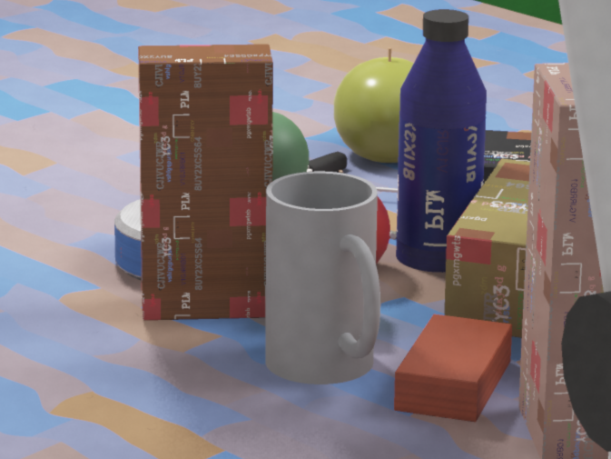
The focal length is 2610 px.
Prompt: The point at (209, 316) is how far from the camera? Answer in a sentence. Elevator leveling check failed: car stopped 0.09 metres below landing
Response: Measured from the camera, the point at (209, 316) is 1.66 metres away.

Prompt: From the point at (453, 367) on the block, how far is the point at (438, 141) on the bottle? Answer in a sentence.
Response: The point at (453, 367) on the block and the point at (438, 141) on the bottle are 0.22 metres apart.

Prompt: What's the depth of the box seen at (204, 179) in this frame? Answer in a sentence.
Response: The box seen at (204, 179) sits 1.63 metres from the camera.

